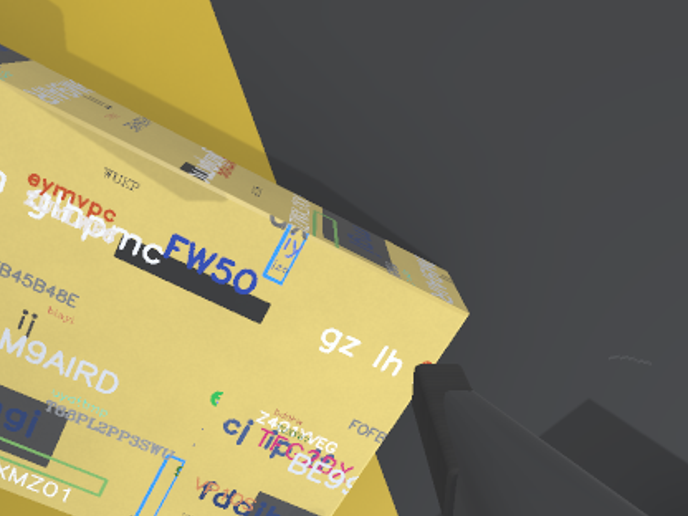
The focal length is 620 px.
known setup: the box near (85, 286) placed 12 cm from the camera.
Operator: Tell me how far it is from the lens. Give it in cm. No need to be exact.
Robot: Based on your figure, 12 cm.
